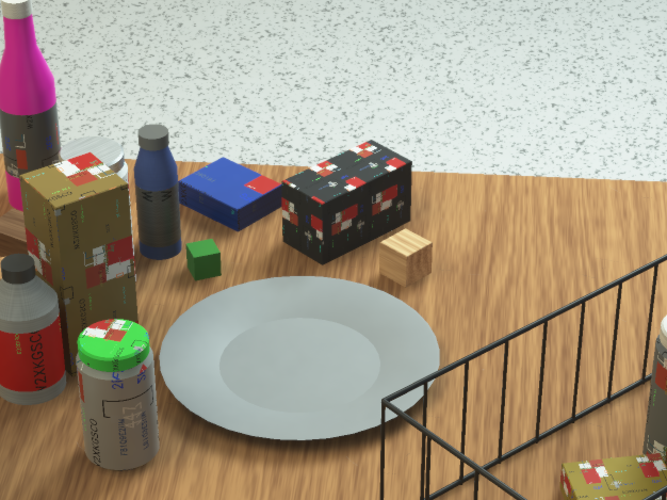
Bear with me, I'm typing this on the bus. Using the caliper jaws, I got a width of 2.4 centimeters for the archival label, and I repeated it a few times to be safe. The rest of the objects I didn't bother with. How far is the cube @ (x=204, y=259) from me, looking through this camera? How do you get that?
Physical size ~ 3.4 cm
Edge pixels: (187, 263), (220, 256)
Size in the image = sqrt((220 - 187)**2 + (263 - 256)**2) = 34 px
Focal length ~ 1990 px
Distance = focal length * physical size / size in the image = 1990 * 3.4 / 34 = 199.0 cm
